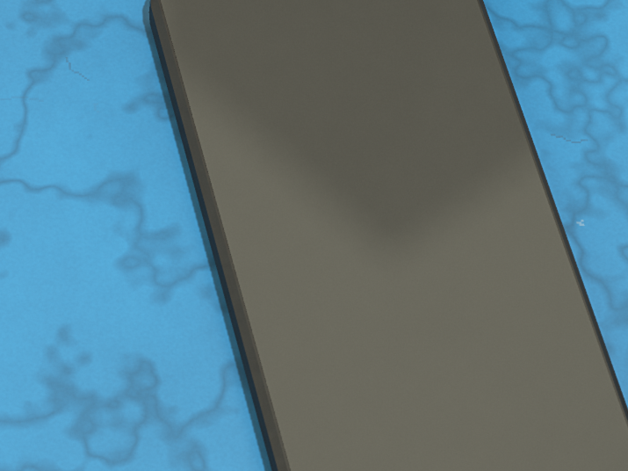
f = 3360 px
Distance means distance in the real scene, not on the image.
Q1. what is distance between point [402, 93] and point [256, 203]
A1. It's about 1.8 inches.

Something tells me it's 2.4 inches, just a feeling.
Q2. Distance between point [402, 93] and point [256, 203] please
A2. Roughly 1.8 inches in a straight line.

